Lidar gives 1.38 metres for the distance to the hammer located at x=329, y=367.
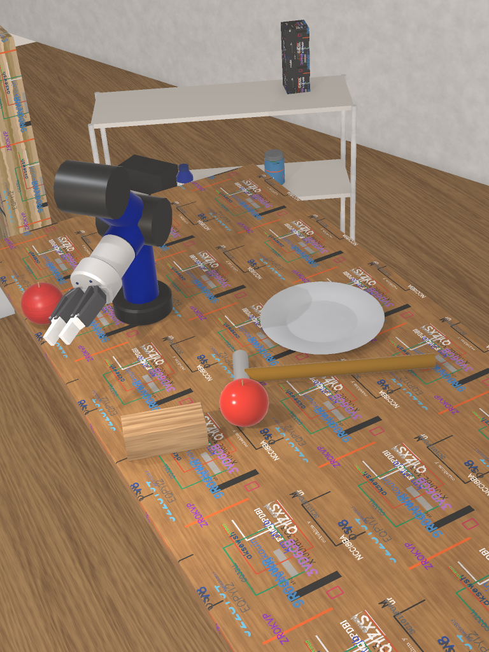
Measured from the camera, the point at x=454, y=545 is 1.13 metres away.
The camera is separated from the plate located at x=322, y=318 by 1.51 metres.
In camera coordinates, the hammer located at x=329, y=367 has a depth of 1.38 metres.
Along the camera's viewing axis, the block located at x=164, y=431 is 1.26 metres out.
